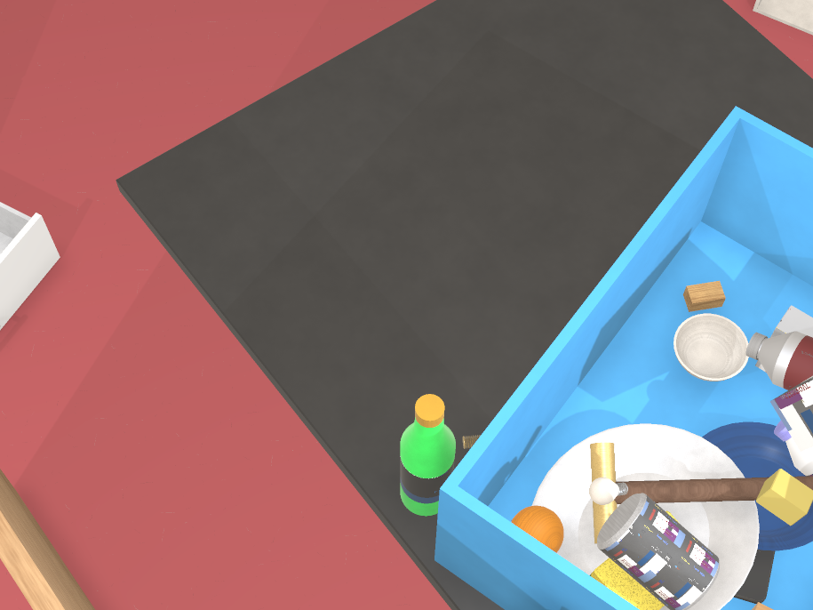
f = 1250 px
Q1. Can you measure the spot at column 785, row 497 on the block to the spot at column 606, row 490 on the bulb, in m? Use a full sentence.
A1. A string stretched from the spot at column 785, row 497 on the block to the spot at column 606, row 490 on the bulb would measure 0.19 m.

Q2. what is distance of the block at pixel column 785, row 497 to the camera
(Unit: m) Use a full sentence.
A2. Along the camera's viewing axis, the block at pixel column 785, row 497 is 1.32 m out.

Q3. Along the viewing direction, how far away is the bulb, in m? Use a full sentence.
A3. The bulb has a depth from the camera of 1.34 m.

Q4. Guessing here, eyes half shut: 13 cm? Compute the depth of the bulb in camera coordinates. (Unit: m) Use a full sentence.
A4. The camera depth at the bulb is 1.34 m.

